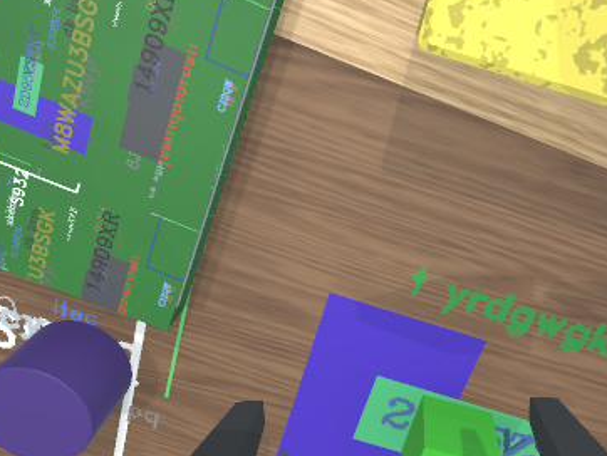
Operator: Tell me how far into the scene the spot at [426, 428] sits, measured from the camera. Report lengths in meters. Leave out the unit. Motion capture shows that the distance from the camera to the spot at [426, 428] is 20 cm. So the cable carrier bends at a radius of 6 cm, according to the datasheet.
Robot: 0.2
